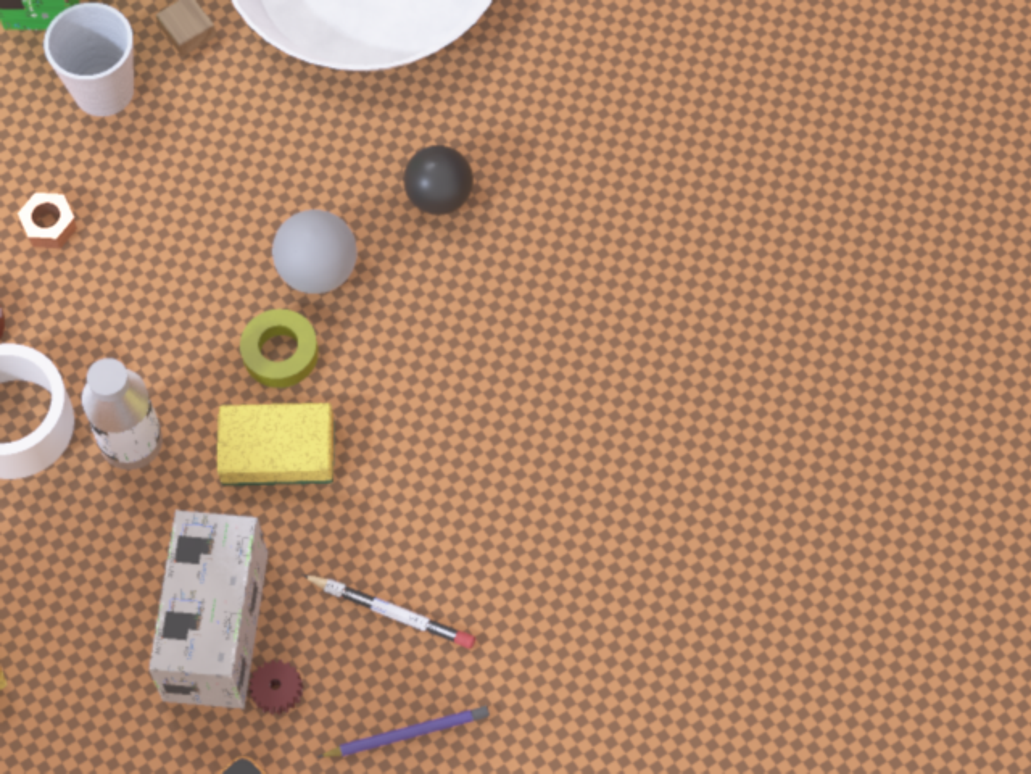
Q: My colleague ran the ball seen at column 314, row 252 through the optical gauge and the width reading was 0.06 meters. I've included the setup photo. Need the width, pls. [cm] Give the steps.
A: True size ~ 6.0 cm (your figure)
There's nothing to calculate: the width is 6.0 cm.
